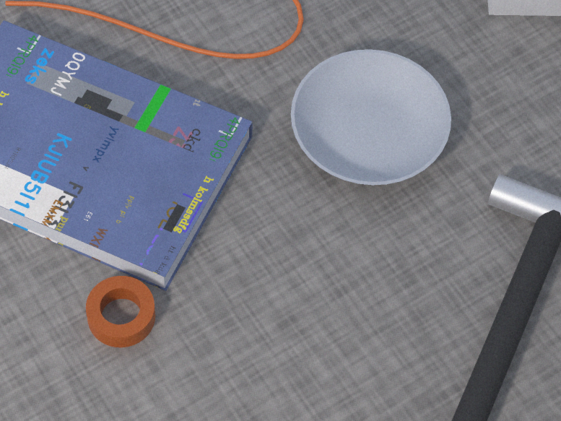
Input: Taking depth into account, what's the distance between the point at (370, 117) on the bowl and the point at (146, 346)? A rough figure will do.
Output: Approx. 0.3 m
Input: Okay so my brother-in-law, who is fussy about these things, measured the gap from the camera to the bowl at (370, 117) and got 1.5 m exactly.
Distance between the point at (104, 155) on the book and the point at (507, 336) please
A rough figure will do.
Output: Approx. 0.4 m
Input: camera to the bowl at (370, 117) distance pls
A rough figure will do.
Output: 1.5 m
